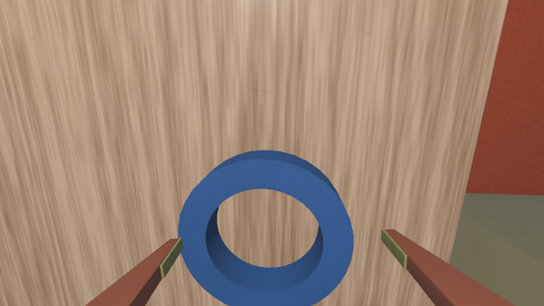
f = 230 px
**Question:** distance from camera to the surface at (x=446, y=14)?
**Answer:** 13cm

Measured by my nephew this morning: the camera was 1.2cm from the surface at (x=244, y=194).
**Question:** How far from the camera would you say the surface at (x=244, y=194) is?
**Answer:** That 1.2cm doesn't fit this picture. I'd estimate 17cm.

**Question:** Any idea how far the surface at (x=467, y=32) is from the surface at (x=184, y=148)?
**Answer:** 19cm

